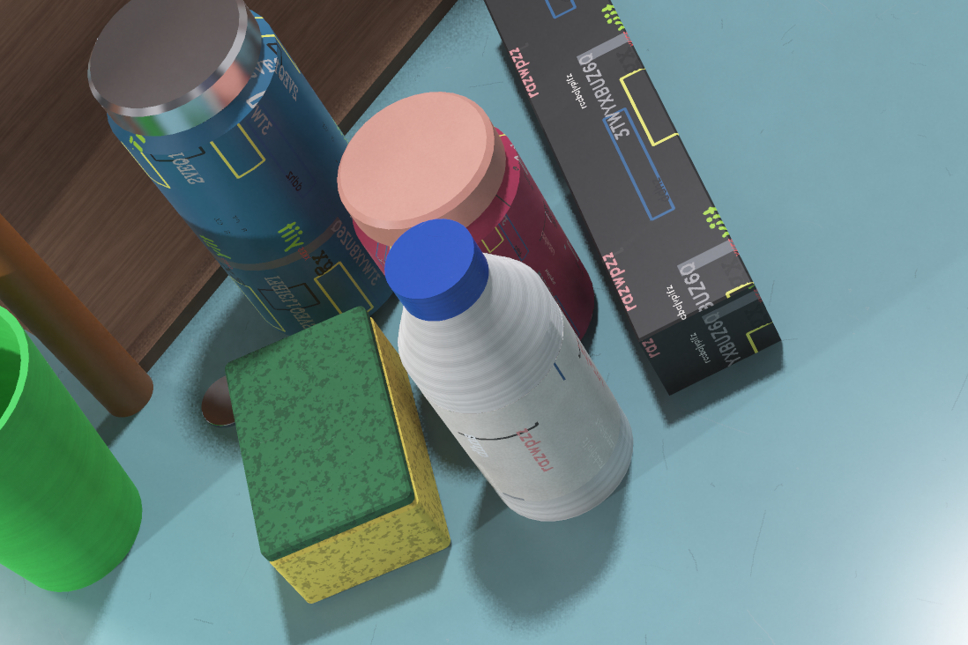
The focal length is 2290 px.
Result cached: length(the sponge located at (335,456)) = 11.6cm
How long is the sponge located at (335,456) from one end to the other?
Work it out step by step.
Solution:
Actual span = 11.6 cm (as stated)
No estimate is needed, so the answer is 11.6 cm.
